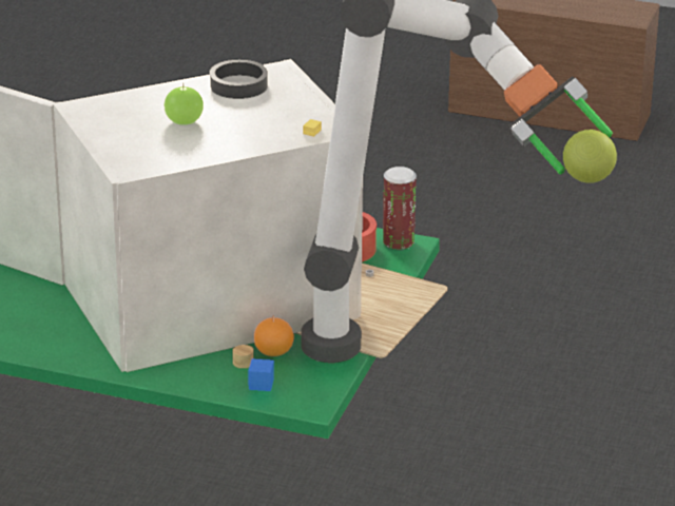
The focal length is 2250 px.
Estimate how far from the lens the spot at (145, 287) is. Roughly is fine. 3.4 m
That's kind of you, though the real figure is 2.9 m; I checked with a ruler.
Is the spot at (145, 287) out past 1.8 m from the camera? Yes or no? yes
